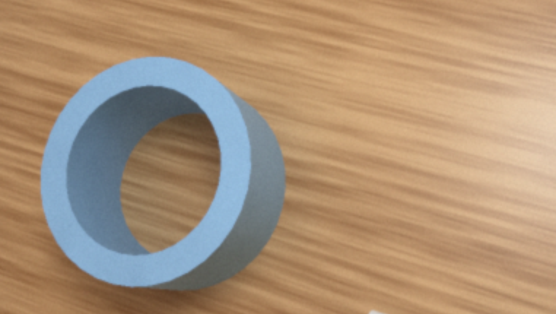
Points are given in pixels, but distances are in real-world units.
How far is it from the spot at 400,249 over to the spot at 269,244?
about 2.5 in
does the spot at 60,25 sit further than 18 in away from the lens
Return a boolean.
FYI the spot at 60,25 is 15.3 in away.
false
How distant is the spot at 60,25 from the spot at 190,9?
about 2.8 in
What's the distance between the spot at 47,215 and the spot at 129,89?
about 2.5 in
